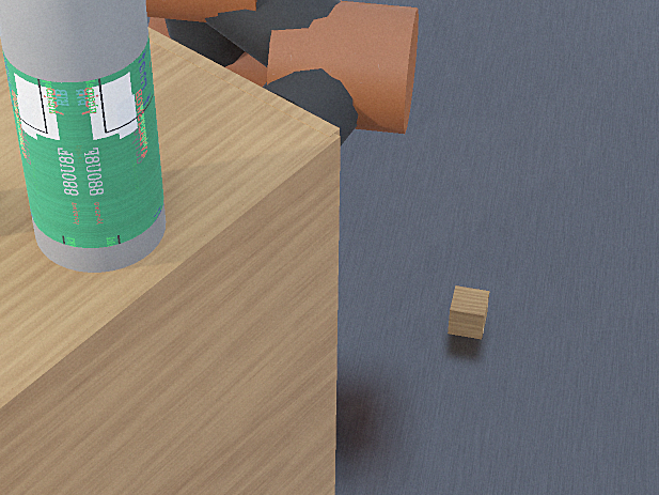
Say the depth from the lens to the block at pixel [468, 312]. 133.6 centimeters.
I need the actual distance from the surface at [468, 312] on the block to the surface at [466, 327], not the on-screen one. 1.9 centimeters.
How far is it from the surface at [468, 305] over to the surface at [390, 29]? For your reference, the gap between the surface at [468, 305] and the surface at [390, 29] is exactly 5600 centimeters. 5600 centimeters can't be right. It looks like about 26.5 centimeters.
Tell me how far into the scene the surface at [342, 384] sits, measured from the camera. 131.7 centimeters.
